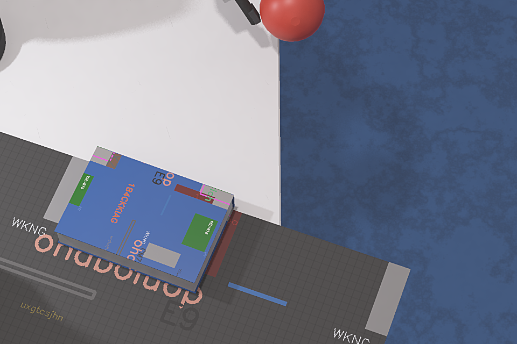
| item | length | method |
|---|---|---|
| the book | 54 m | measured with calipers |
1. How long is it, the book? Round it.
About 0.2 m, going by the photo. Is 54 m a typo?
